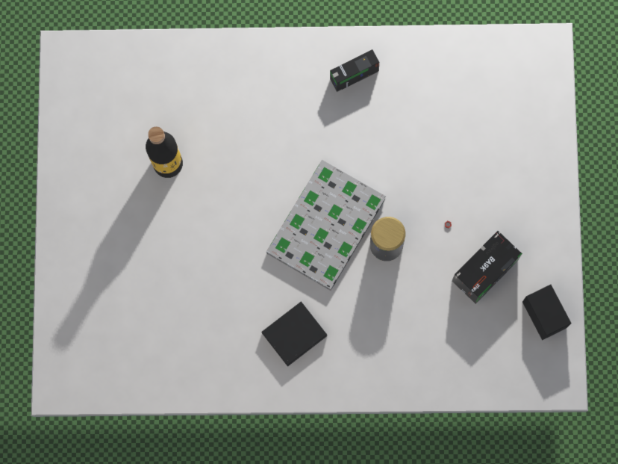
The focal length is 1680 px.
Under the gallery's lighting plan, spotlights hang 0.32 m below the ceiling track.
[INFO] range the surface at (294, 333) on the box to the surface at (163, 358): 0.26 m.
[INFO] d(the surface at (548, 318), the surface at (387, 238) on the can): 0.34 m.
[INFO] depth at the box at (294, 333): 3.27 m.
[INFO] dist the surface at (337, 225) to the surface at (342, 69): 0.31 m.
